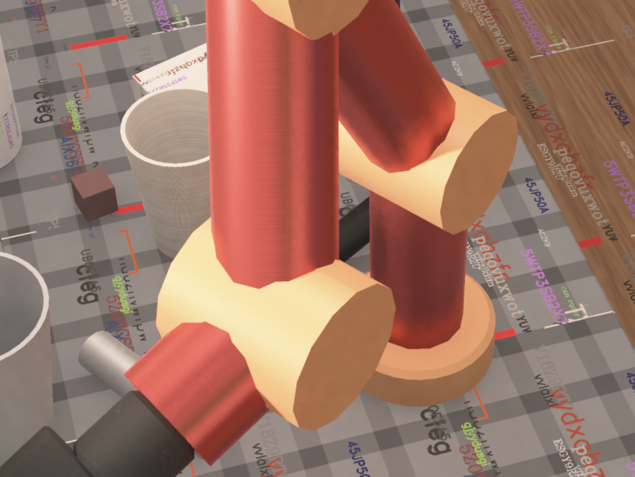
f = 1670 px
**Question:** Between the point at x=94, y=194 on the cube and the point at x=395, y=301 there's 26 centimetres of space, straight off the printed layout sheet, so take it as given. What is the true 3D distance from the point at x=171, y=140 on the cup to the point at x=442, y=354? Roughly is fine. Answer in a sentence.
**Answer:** In the real scene, the point at x=171, y=140 on the cup and the point at x=442, y=354 are separated by 25 centimetres, point to point.

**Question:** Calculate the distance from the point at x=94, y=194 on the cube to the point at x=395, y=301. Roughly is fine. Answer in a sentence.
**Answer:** Between the point at x=94, y=194 on the cube and the point at x=395, y=301, the distance is 26 centimetres.

